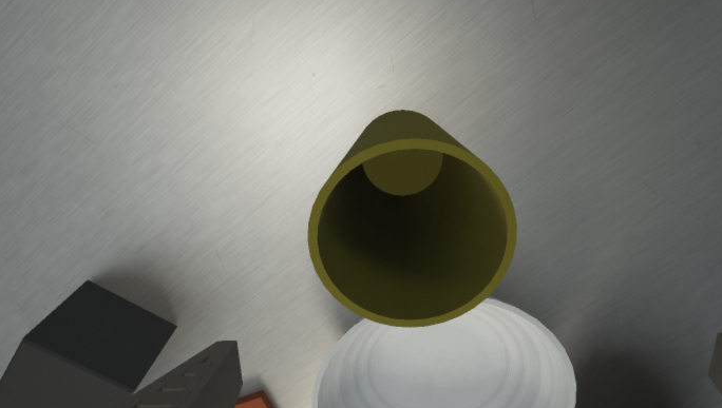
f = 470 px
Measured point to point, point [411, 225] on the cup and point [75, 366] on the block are 16cm apart.
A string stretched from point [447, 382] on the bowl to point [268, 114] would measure 18cm.
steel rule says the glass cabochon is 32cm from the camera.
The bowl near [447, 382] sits 28cm from the camera.
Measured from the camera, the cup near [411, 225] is 21cm away.
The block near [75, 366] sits 23cm from the camera.
